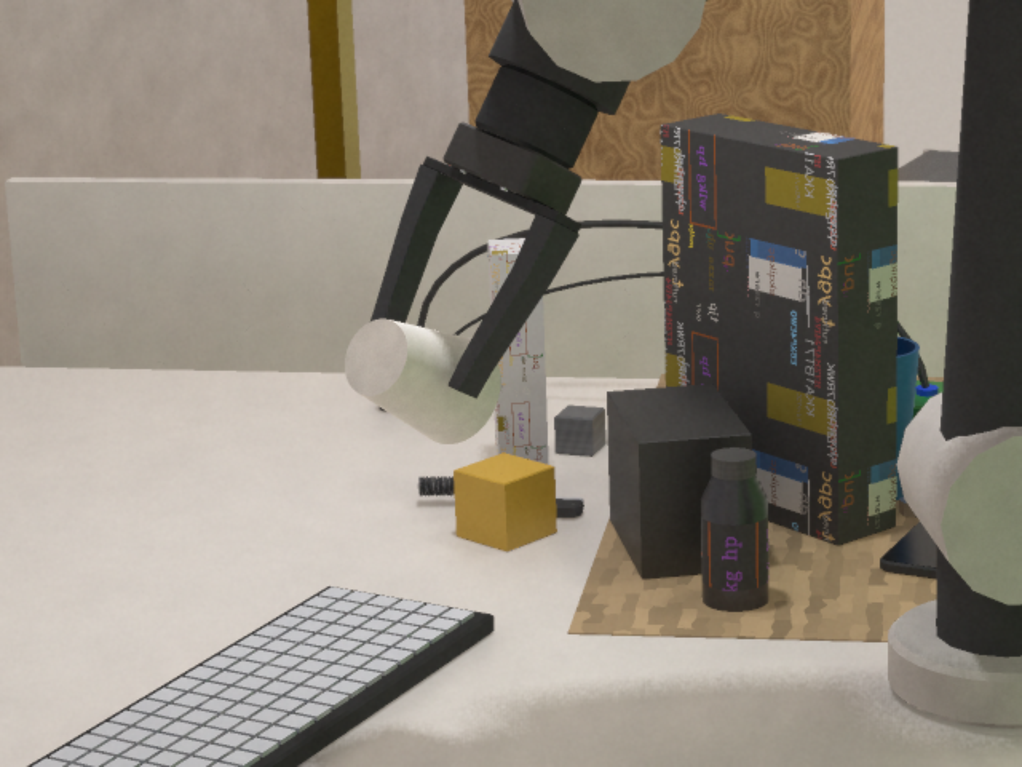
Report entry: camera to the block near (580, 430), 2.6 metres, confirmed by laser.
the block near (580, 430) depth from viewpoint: 2.6 metres
